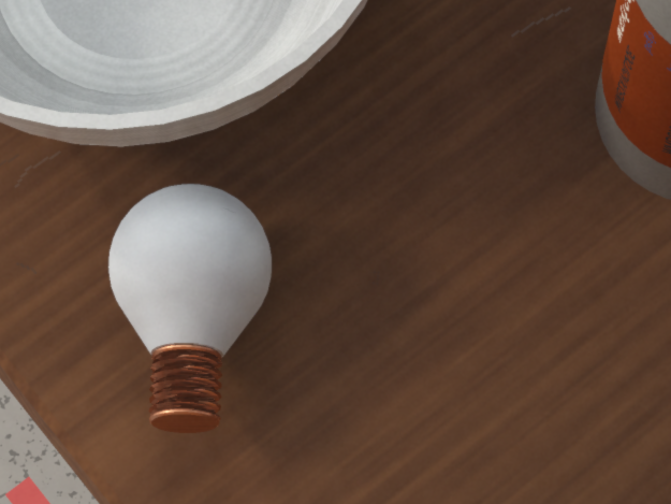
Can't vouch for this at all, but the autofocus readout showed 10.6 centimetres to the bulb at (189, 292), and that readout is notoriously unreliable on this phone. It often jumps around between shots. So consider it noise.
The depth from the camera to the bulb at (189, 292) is 40.5 centimetres.
